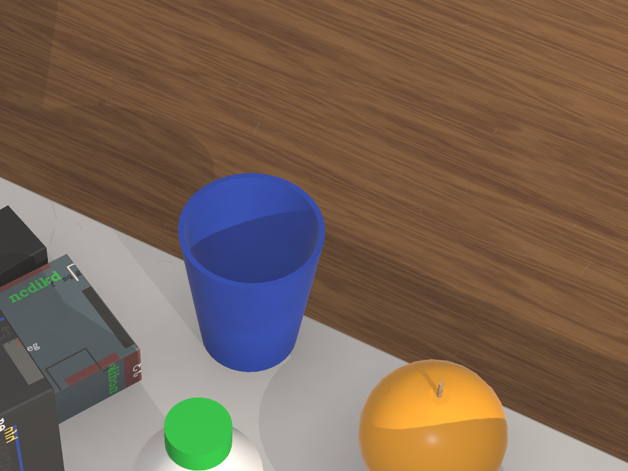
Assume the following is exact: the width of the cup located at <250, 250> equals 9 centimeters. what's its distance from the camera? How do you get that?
True size: about 9.0 cm (from the question)
Endpoints: (190, 285), (319, 256)
Apparent size = sqrt((319 - 190)^2 + (285 - 256)^2) = 132 px
Focal length: about 1840 px
Distance from the camera = focal length * true size / apparent size = 1840 * 9.0 / 132 = 125.5 cm
